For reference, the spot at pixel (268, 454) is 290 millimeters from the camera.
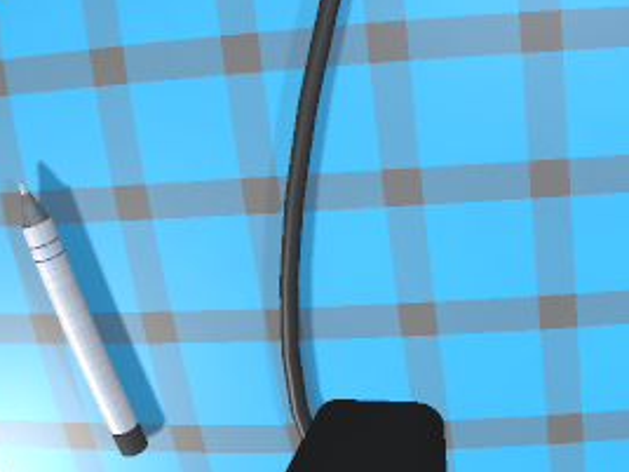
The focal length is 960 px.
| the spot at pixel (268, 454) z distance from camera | 290 millimeters |
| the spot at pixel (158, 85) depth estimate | 253 millimeters |
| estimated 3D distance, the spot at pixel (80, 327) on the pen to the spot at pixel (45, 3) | 91 millimeters |
